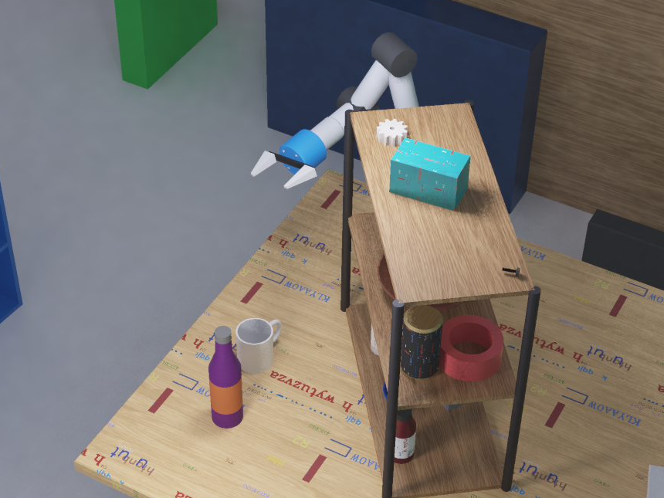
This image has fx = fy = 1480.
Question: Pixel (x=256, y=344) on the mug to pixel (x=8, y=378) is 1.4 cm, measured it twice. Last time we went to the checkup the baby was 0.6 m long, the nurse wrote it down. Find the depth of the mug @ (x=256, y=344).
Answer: The depth is 2.84 m.

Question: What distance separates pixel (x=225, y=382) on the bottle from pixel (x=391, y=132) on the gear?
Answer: Straight line: 0.55 m.

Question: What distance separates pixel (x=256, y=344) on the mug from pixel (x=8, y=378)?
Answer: 1.4 cm can't be right. It looks like about 1.4 m.

